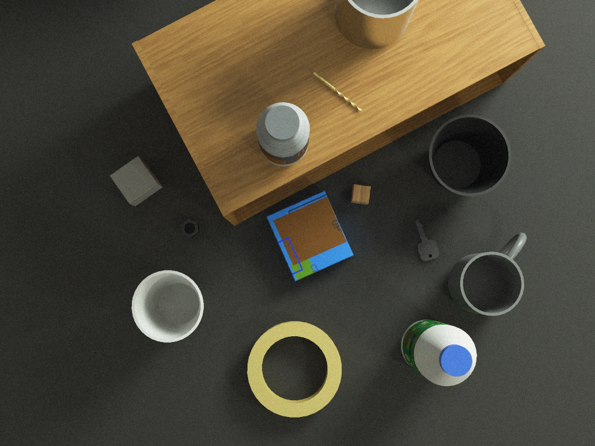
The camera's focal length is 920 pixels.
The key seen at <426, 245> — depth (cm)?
107.4 cm.

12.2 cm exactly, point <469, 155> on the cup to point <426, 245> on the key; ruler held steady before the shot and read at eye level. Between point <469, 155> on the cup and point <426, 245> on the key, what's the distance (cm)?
12.2 cm.

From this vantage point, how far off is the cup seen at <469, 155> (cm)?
111.4 cm.

